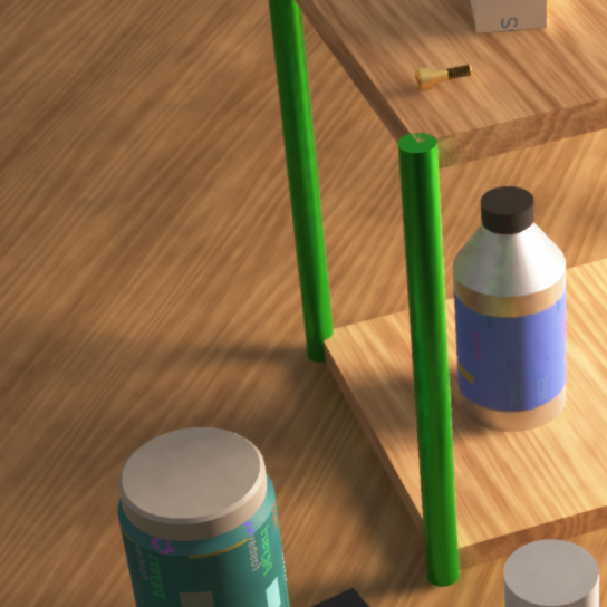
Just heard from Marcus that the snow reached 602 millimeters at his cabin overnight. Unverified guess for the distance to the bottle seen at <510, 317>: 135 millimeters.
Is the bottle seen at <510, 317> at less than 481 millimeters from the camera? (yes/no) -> No
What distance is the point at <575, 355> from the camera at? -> 1145 millimeters
